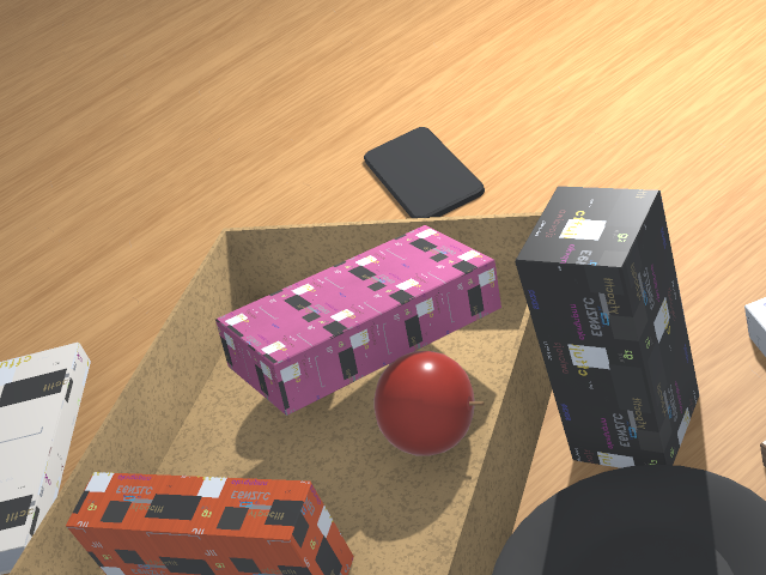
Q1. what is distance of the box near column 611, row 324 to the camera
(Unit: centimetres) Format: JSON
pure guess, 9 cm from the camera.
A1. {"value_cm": 73}

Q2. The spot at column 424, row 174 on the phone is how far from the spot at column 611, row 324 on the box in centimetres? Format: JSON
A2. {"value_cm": 45}

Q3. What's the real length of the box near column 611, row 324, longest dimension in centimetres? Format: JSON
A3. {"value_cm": 19}

